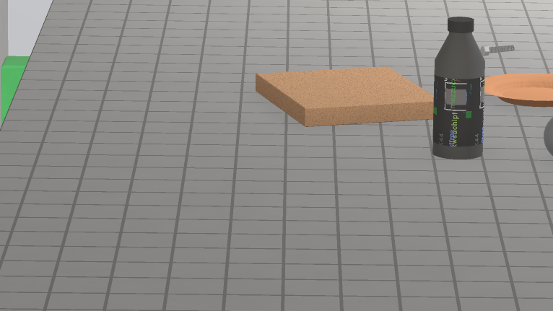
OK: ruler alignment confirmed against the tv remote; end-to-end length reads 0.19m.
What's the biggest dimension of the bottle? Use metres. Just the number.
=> 0.16
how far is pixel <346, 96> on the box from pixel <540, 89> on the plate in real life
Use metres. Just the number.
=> 0.28
